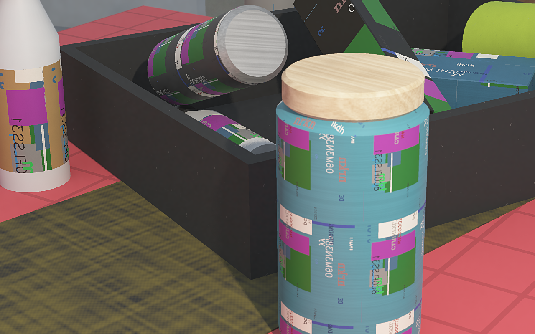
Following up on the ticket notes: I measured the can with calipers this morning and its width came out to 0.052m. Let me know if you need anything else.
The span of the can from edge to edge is 0.052m.
